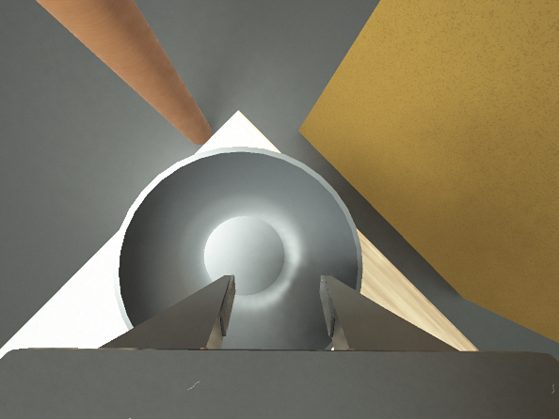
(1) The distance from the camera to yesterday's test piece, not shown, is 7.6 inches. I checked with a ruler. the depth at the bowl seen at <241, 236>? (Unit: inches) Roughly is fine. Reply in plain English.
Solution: I'd say 7 inches.
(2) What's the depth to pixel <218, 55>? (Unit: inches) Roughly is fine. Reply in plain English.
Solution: It's about 37 inches away.
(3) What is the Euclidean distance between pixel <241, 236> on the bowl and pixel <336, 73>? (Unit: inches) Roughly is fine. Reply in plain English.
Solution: About 19 inches.
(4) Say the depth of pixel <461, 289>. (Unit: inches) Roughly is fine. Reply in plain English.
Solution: The camera is 39 inches from pixel <461, 289>.
